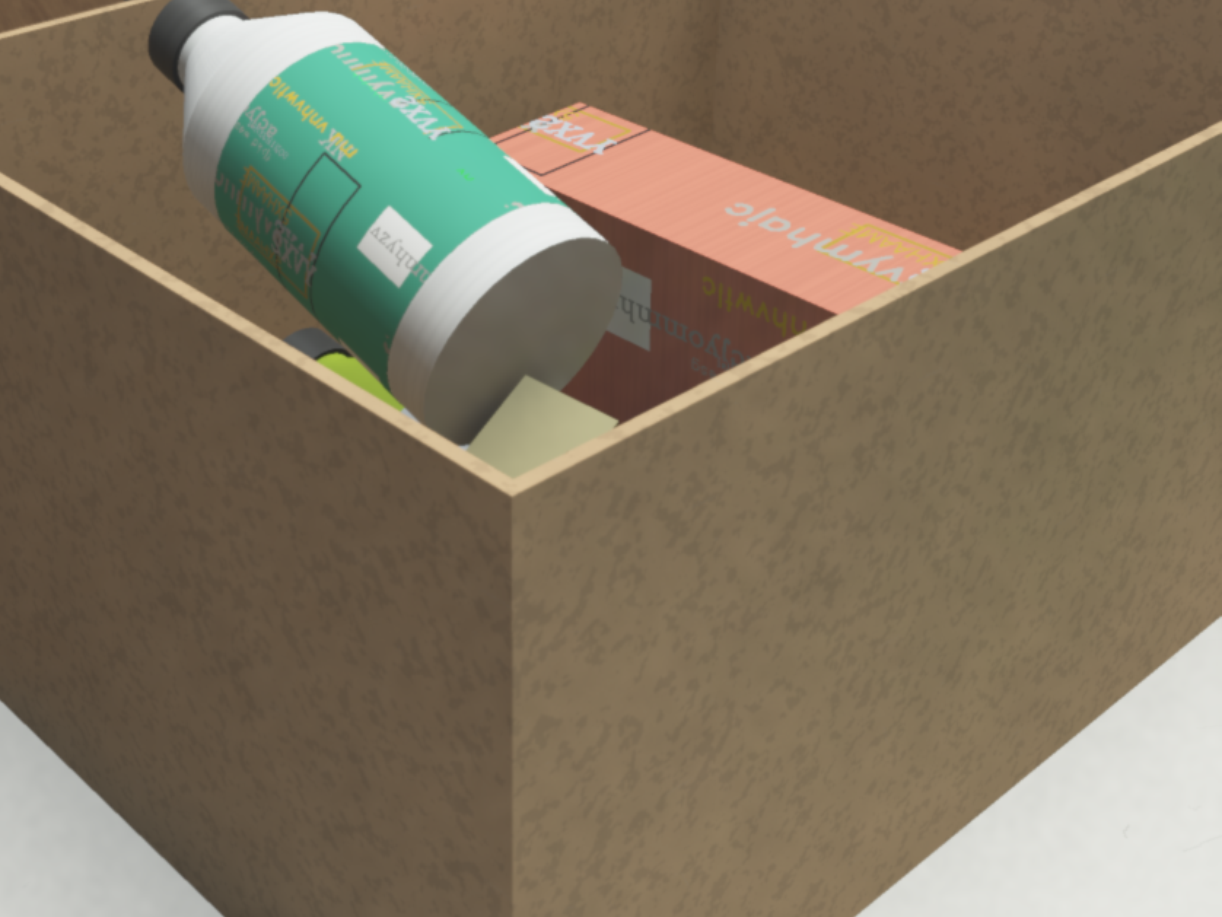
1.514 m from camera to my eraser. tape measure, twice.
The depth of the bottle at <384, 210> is 0.447 m.
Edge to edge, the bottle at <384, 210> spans 0.066 m.
